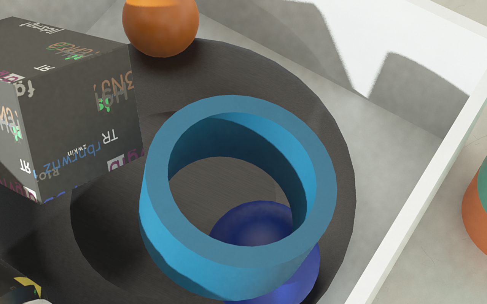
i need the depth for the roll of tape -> 0.404 m
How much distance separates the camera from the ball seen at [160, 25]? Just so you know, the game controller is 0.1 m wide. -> 0.483 m
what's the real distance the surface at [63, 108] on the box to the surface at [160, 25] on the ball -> 0.139 m
